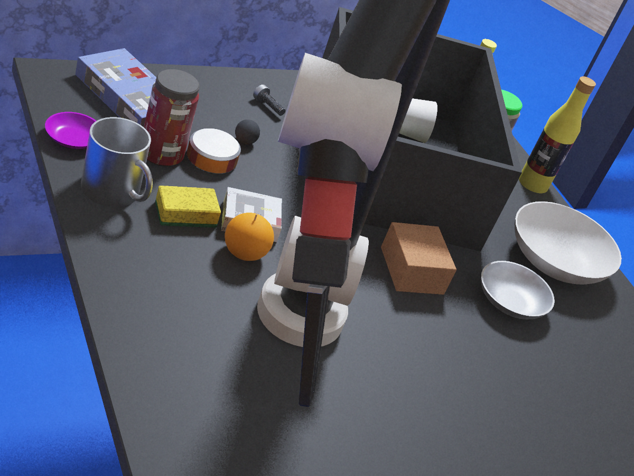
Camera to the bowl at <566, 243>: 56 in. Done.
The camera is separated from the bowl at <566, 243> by 56 in.
